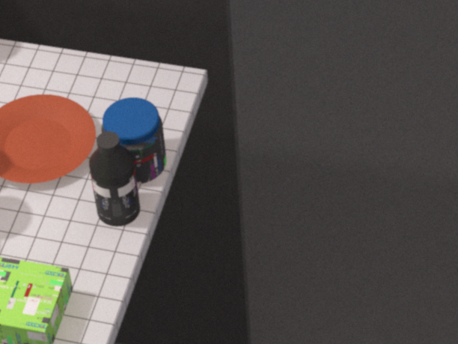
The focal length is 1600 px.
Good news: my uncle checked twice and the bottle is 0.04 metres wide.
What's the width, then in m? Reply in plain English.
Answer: 0.04 metres, as you mentioned.
